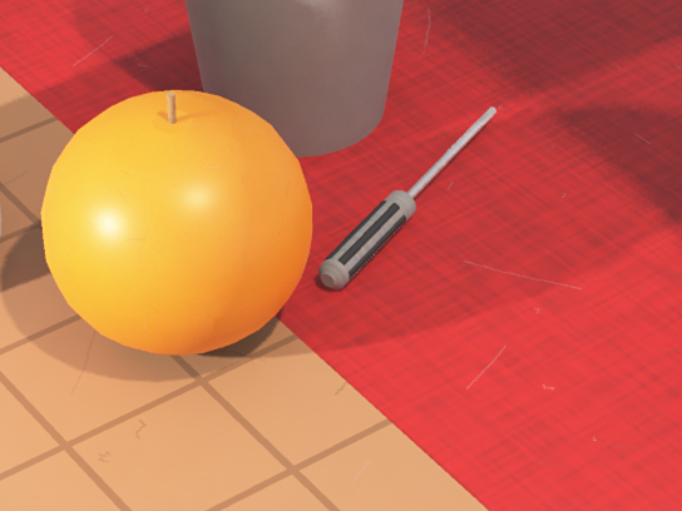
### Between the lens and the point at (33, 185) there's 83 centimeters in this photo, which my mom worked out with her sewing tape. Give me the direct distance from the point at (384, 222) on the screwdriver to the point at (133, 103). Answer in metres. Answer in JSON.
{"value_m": 0.104}

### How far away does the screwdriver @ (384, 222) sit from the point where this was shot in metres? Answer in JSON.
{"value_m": 0.799}

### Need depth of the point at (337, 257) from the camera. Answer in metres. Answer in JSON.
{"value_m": 0.784}

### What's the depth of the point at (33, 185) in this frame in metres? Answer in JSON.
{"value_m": 0.83}

